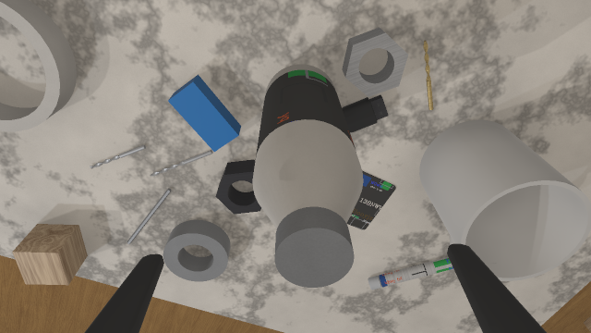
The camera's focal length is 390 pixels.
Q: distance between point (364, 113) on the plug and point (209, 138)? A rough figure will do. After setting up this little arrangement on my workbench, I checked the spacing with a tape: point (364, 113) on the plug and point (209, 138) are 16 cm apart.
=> 16 cm
